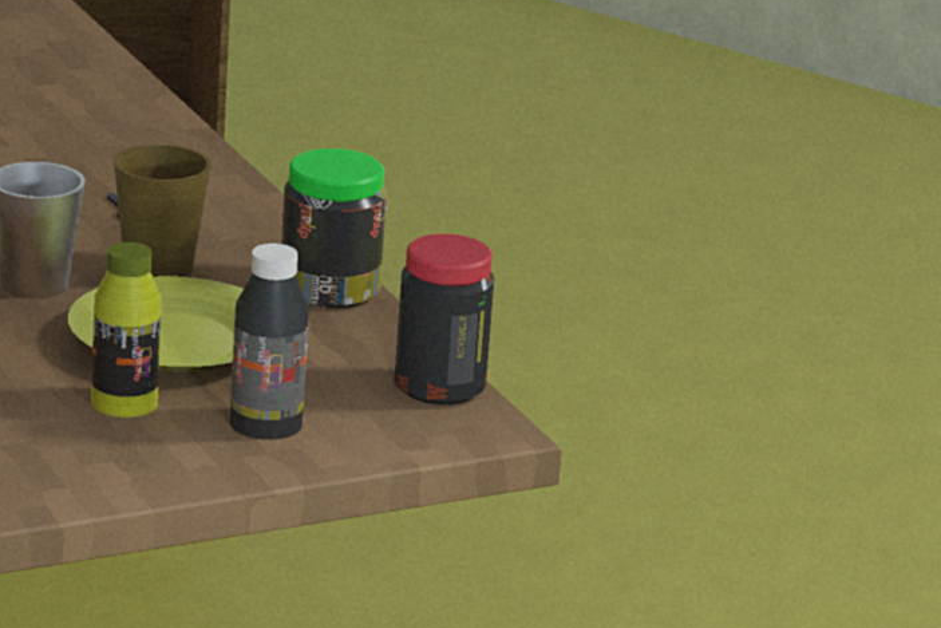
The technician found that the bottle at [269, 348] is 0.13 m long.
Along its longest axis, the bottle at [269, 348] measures 0.13 m.
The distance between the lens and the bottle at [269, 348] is 2.59 m.
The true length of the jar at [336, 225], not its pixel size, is 0.11 m.
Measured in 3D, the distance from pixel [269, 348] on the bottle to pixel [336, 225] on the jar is 0.21 m.
